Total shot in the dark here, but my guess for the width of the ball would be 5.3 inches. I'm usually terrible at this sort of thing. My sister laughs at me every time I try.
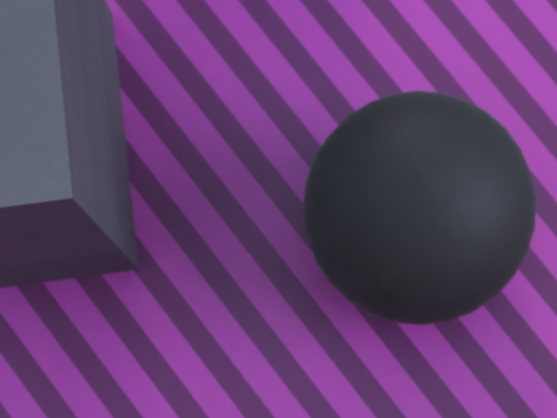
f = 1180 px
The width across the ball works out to 1.6 inches.
